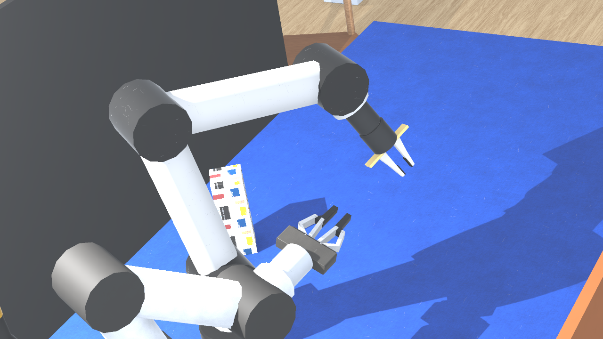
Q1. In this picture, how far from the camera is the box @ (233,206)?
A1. I'd estimate 2.34 m.

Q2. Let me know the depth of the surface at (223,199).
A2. The camera is 2.33 m from the surface at (223,199).

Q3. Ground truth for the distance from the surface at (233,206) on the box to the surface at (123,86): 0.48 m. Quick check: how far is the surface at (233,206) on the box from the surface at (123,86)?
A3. Using the given value, 0.48 m.

